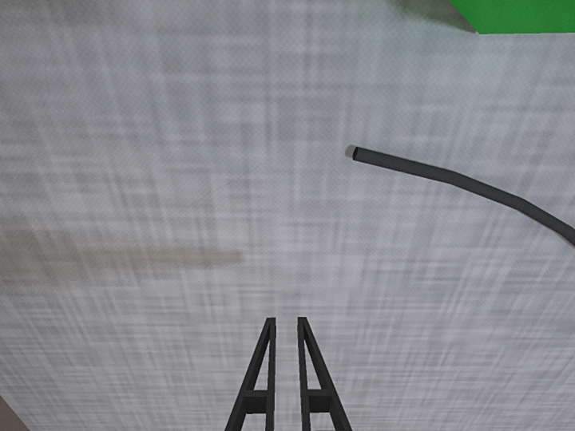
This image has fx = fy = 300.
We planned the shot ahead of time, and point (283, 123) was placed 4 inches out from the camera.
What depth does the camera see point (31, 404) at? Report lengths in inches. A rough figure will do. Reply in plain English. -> The camera is 7 inches from point (31, 404).
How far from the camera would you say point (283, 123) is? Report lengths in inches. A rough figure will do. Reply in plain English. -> 4 inches from the camera.
